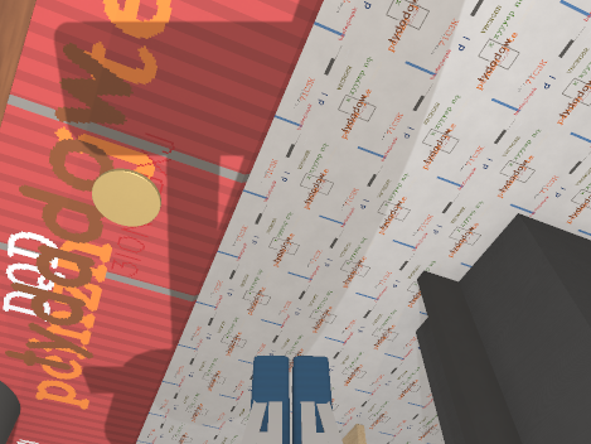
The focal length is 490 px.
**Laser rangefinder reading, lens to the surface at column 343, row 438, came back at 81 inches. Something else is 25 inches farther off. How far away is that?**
That comes to 106 inches.

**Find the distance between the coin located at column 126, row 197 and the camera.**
The depth is 7.1 inches.

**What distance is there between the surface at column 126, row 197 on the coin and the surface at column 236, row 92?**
It comes to 2.3 inches.

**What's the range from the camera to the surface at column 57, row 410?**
10.7 inches from the camera.

